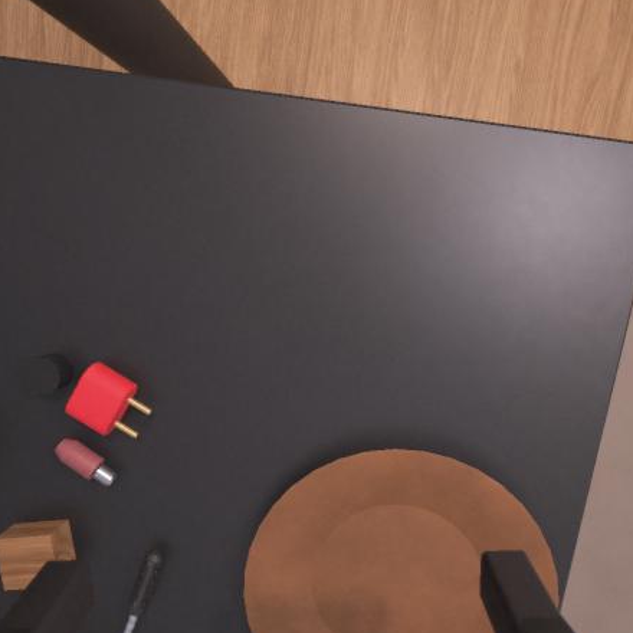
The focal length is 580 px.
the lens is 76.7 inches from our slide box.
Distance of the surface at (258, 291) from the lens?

Approximately 14.7 inches.

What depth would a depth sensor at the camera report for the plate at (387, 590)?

Approximately 15.1 inches.

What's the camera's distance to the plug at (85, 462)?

Approximately 15.1 inches.

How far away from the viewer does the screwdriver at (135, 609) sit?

Approximately 15.5 inches.

